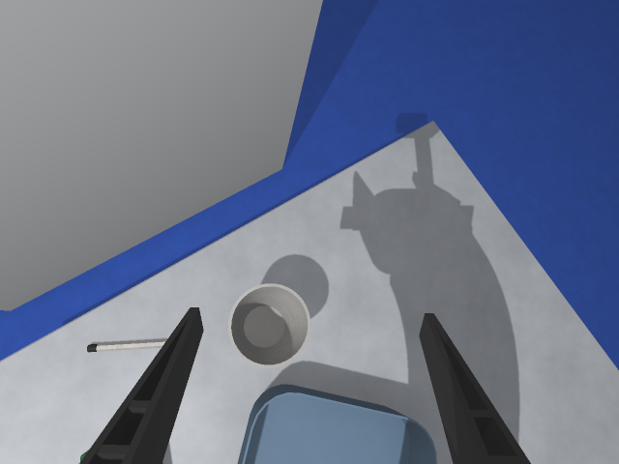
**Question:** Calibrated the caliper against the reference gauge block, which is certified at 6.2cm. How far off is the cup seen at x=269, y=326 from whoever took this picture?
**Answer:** 44.8cm

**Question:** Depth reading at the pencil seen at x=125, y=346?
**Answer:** 41.1cm

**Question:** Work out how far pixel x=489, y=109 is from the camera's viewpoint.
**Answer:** 163cm

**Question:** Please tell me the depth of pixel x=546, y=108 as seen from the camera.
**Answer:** 169.1cm

